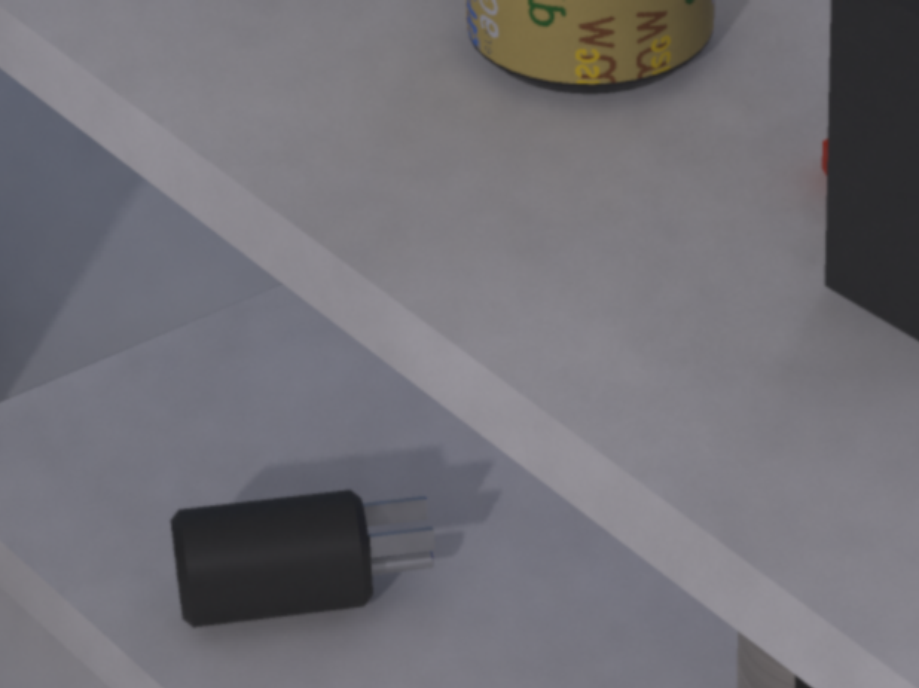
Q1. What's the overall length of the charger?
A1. The span of the charger along its longest direction is 6.2 centimeters.

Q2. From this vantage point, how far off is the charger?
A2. In camera coordinates, the charger has a depth of 89.8 centimeters.

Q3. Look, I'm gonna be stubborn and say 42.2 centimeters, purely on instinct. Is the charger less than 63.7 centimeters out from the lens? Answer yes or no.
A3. no

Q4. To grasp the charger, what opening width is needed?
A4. Edge to edge, the charger spans 2.9 centimeters.

